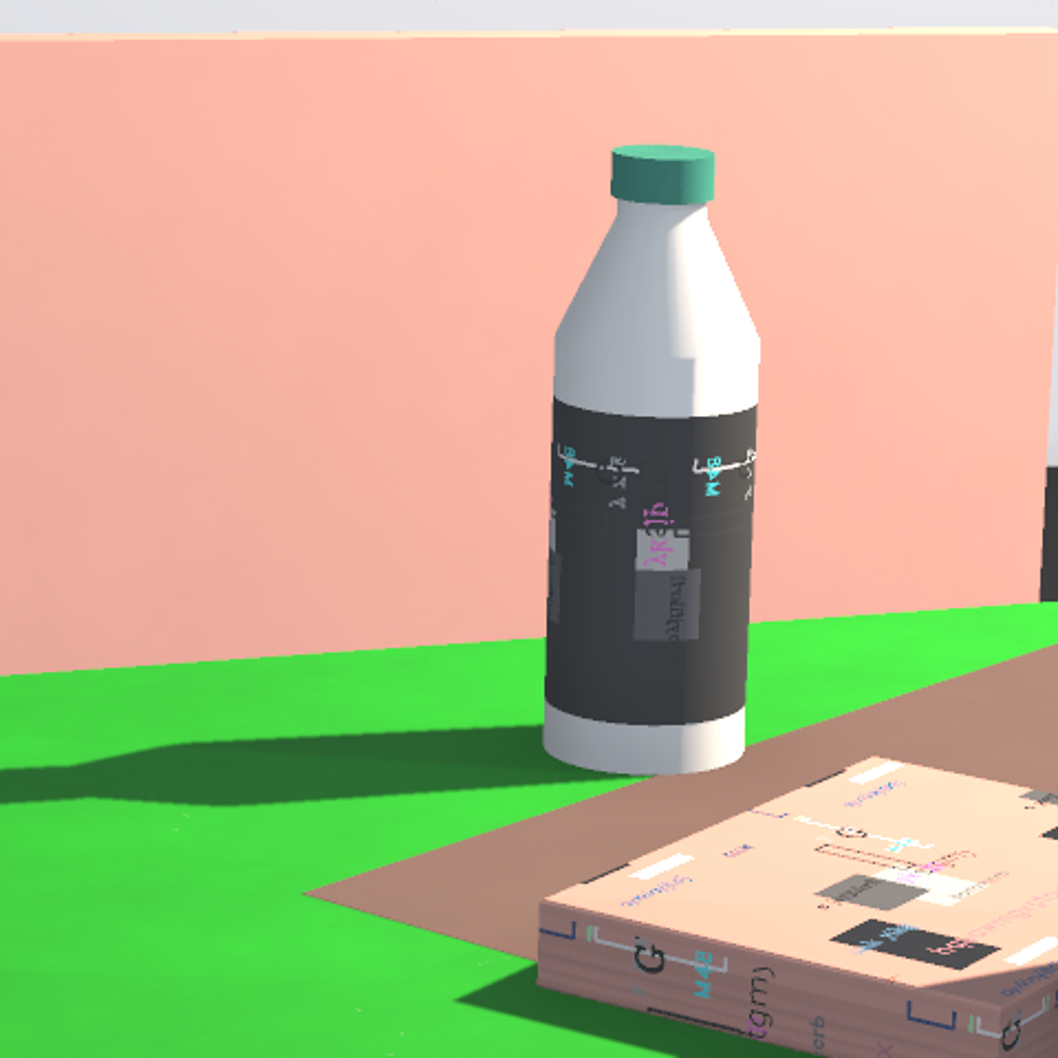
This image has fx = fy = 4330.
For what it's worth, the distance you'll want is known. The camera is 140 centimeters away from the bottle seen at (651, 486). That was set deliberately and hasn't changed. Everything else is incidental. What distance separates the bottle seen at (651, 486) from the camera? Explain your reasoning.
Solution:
Depth = 140.0 cm (from the question)
Answer: 140.0 cm
